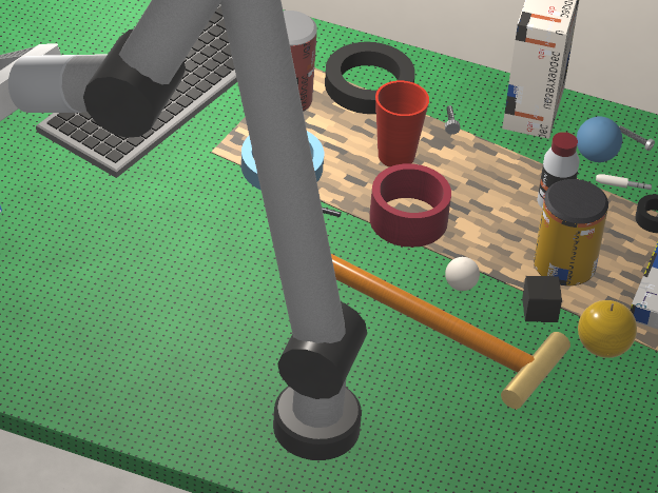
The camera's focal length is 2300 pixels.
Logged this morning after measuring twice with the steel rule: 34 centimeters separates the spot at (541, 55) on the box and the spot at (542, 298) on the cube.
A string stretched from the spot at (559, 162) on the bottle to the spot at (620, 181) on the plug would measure 12 centimeters.
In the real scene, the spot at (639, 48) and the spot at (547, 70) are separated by 49 centimeters, point to point.
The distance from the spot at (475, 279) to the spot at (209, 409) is 36 centimeters.
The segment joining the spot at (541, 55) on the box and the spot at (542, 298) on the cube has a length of 34 centimeters.
